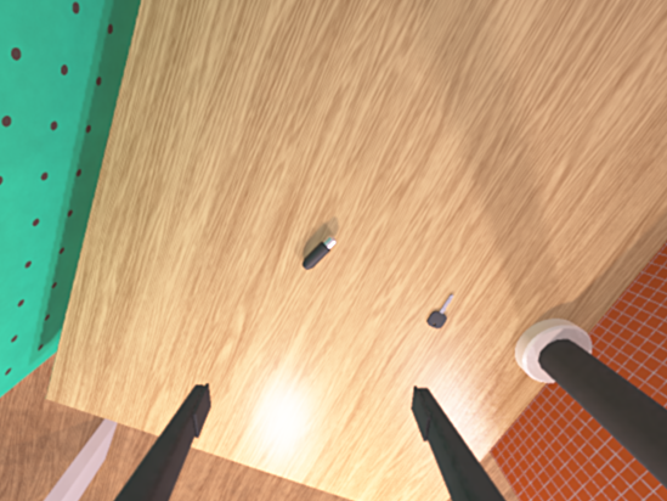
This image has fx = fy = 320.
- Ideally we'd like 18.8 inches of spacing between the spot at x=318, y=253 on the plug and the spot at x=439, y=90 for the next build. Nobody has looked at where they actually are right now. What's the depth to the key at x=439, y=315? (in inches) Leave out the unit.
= 17.4
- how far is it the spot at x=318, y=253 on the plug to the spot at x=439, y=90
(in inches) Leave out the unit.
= 8.6
